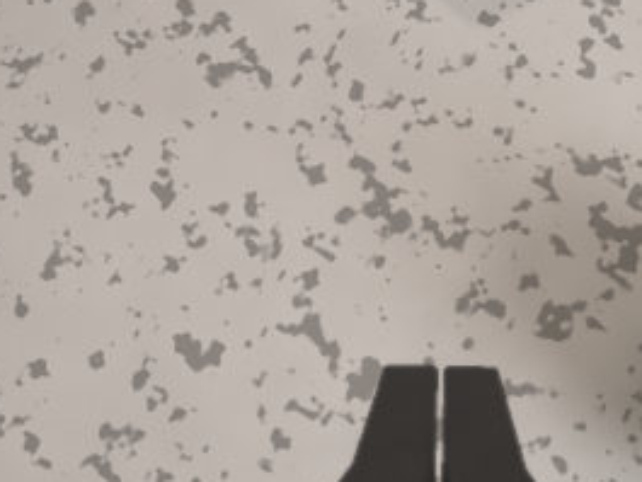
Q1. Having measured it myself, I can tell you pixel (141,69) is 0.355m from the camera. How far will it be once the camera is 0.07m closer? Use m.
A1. 0.285m

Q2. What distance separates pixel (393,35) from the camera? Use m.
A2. 0.338m

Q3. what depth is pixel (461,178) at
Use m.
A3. 0.322m

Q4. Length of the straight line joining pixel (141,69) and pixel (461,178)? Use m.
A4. 0.135m

